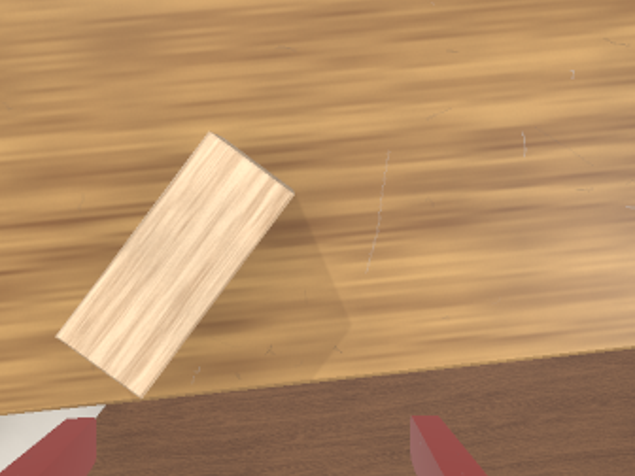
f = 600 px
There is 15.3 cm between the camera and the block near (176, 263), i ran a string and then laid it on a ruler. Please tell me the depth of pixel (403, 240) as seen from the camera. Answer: 18.9 cm
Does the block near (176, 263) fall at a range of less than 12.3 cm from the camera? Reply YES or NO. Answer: NO
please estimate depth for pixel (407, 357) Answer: 19.3 cm
